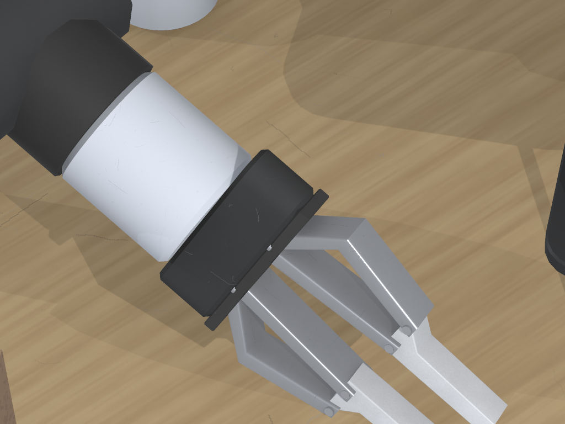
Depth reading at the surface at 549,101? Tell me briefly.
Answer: 1453 mm, roughly.
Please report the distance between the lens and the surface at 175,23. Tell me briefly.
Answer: 1498 mm from the camera.
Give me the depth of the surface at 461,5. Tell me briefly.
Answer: I'd estimate 1514 mm.
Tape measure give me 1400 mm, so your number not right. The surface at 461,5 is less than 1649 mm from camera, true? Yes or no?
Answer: Yes
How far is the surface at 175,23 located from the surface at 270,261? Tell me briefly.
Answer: Straight line: 427 mm.
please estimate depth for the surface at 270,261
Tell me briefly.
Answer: 984 mm.
